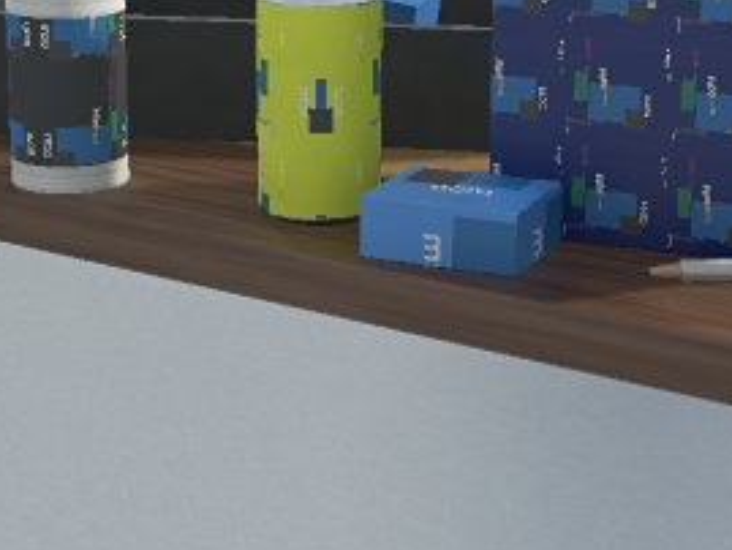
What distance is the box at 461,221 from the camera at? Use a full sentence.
Measured from the camera, the box at 461,221 is 38 inches away.
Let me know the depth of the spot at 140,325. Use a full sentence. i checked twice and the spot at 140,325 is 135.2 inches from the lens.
Relative to the camera, the spot at 140,325 sits at a depth of 135.2 inches.
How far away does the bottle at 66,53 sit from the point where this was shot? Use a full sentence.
The distance between the lens and the bottle at 66,53 is 42.8 inches.
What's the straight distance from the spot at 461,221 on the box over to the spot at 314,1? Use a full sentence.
The Euclidean distance from the spot at 461,221 on the box to the spot at 314,1 measures 5.6 inches.
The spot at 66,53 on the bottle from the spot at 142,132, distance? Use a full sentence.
The spot at 66,53 on the bottle and the spot at 142,132 are 6.1 inches apart.
